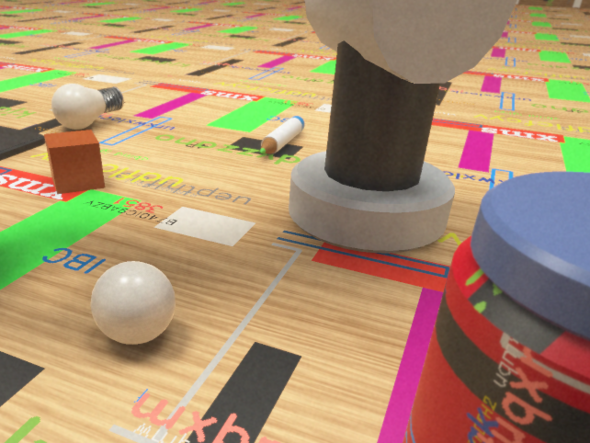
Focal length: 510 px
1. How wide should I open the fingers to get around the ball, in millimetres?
38 mm.
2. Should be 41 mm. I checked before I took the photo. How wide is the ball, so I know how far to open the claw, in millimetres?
41 mm.
